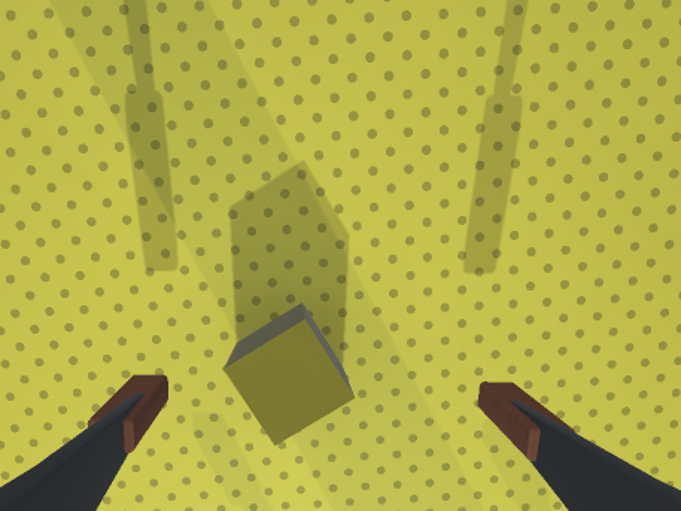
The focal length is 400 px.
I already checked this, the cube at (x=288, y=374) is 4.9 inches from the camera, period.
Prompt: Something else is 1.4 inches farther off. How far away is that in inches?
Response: 6.3 inches

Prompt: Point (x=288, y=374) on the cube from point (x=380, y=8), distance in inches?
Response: Approximately 5.2 inches

